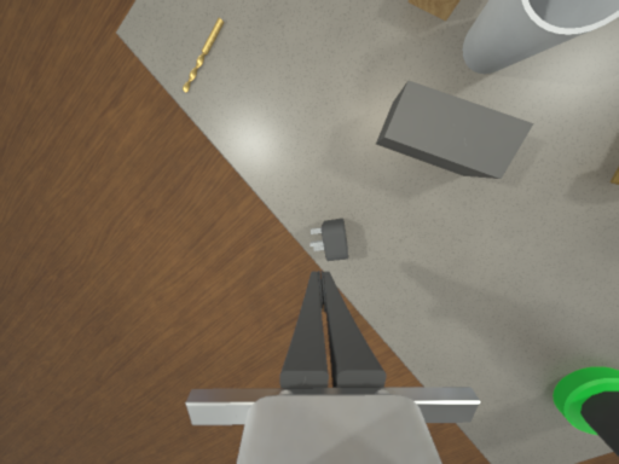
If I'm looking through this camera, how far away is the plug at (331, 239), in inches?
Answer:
10.2 inches
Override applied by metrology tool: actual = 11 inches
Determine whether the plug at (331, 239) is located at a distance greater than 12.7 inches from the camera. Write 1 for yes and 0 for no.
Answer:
0
